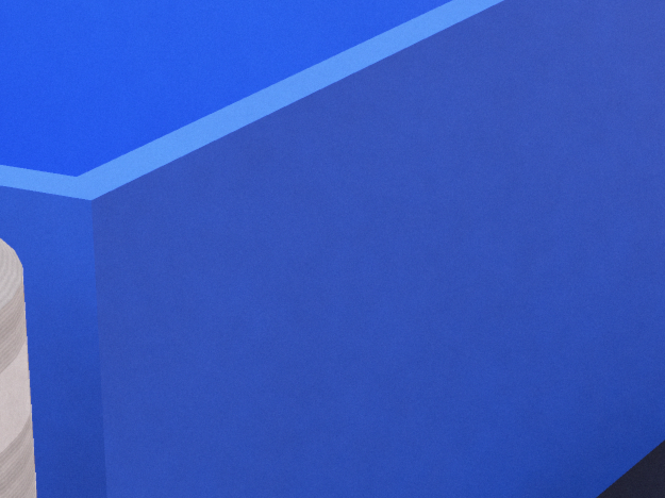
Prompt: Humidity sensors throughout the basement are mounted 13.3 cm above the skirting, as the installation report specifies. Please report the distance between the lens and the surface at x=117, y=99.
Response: 80.3 cm

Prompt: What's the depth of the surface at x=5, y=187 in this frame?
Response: 45.2 cm

